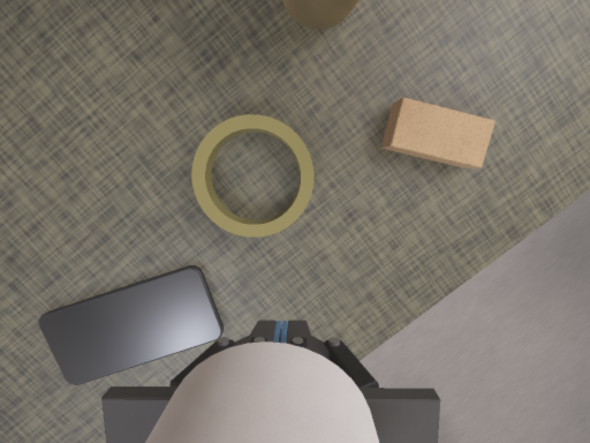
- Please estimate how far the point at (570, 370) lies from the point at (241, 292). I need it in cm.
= 130.7
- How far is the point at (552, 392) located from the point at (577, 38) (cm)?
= 124.9
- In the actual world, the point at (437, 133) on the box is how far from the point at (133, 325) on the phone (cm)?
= 30.6
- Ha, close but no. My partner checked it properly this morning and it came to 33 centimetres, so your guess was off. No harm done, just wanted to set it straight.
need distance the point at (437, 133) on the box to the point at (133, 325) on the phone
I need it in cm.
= 33
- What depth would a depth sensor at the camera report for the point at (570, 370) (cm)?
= 116
